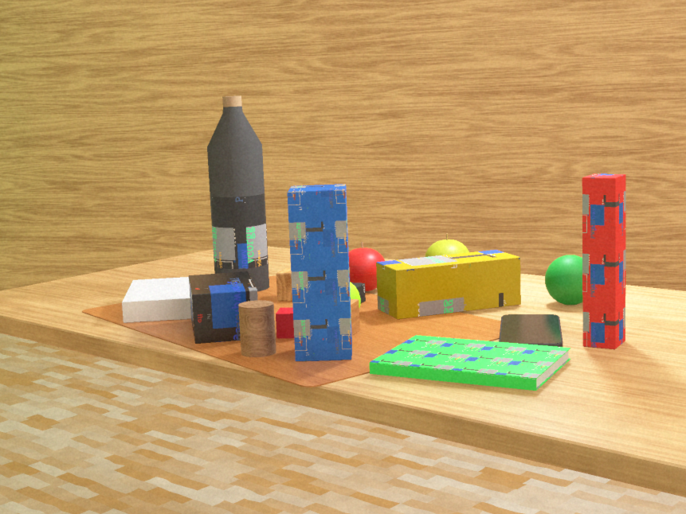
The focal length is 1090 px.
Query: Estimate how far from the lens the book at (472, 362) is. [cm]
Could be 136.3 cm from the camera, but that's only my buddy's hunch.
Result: 122.5 cm
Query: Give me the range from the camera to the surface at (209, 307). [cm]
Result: 141.1 cm
